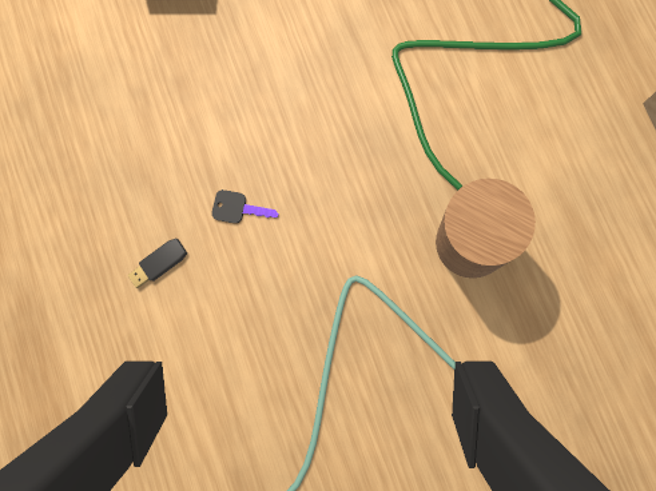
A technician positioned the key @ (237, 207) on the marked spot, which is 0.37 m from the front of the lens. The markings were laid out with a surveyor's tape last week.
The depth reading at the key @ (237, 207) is 0.37 m.
